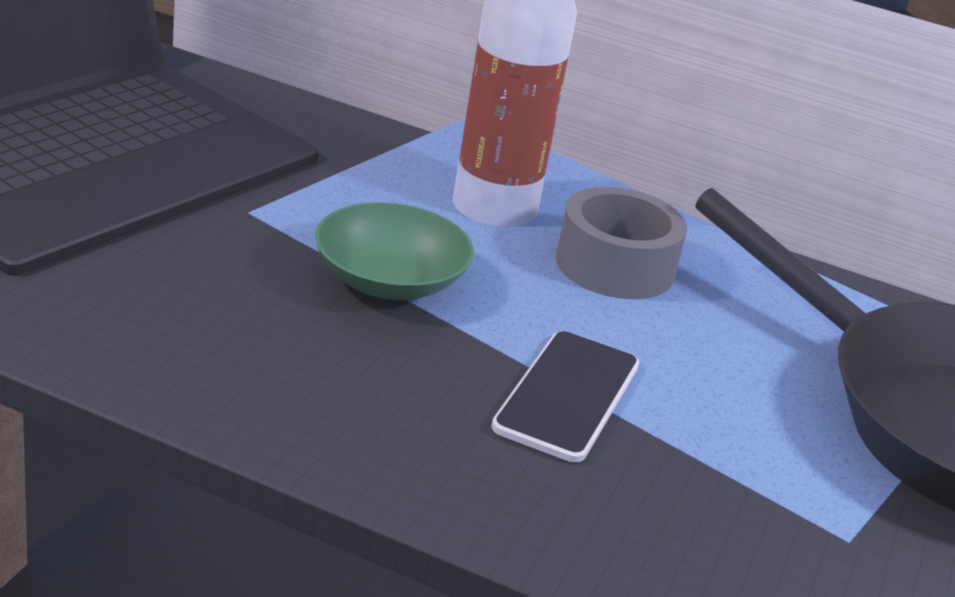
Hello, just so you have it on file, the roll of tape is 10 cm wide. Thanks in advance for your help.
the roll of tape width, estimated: 10 cm
